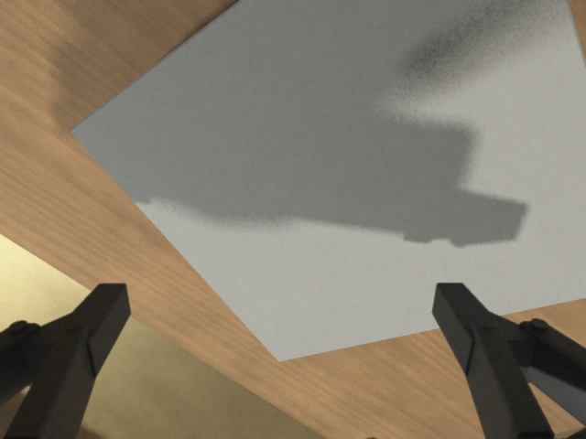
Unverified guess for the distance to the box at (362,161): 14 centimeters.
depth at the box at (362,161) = 17.4 centimeters
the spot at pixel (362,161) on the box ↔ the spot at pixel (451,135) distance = 3.5 centimeters
